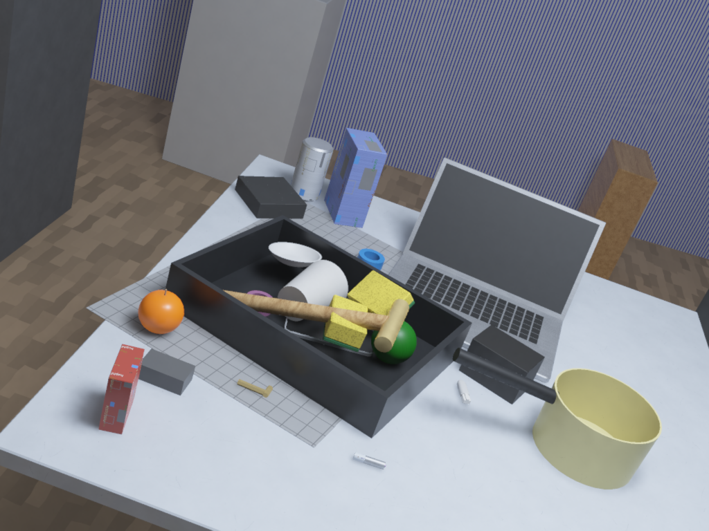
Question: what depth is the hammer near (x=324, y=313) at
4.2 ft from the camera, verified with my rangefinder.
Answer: 4.2 ft.

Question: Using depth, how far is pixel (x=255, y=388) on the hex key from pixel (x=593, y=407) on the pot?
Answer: 1.8 ft.

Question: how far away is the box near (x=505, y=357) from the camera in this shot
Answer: 4.5 ft.

